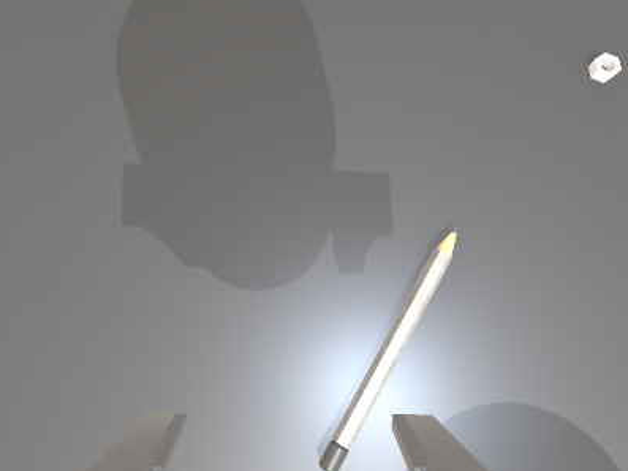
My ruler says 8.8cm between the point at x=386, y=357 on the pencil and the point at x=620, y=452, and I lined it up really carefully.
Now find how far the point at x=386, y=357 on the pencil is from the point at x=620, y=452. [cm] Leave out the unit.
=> 8.8
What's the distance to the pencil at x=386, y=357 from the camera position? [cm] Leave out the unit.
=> 15.7
